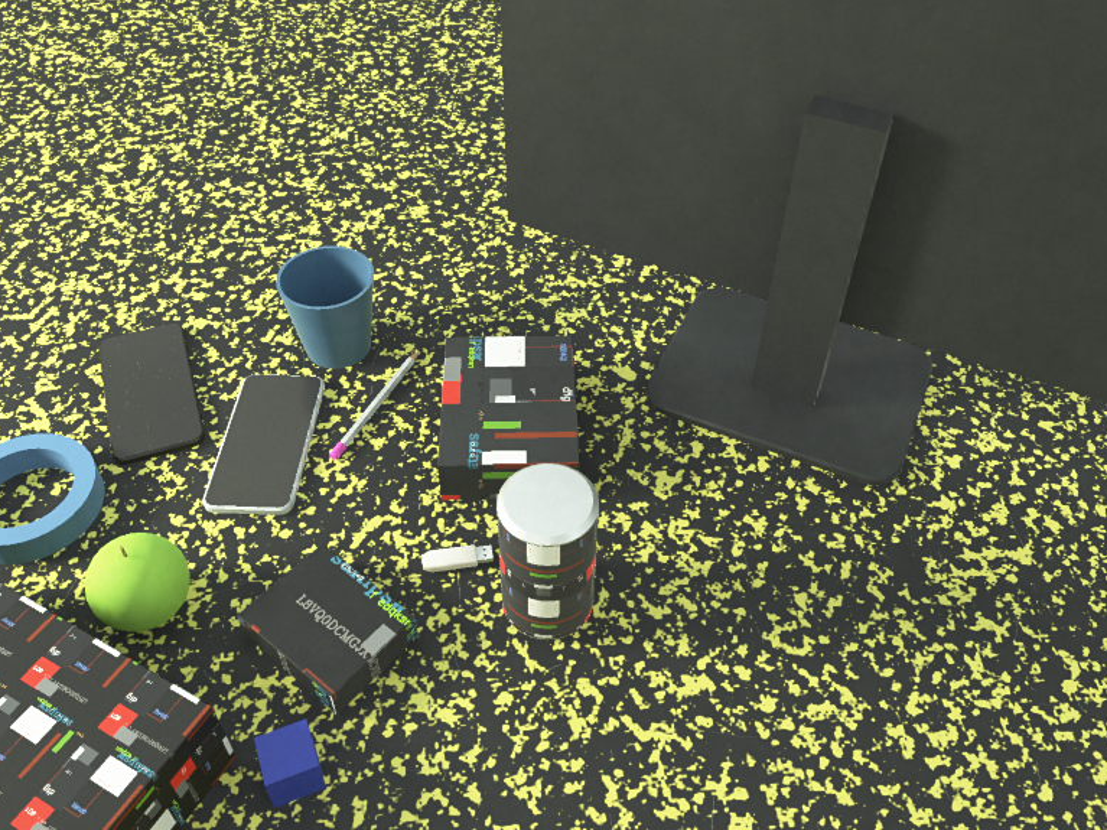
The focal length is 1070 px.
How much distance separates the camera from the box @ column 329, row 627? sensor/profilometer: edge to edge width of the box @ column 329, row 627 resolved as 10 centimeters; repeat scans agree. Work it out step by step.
Actual size ~ 10.0 cm, as given
Edge pixels: (277, 580), (381, 670)
Size in pixels = sqrt((381 - 277)**2 + (670 - 580)**2) = 138 px
Depth = focal length * actual size / size in pixels = 1070 * 10.0 / 138 = 77.5 cm
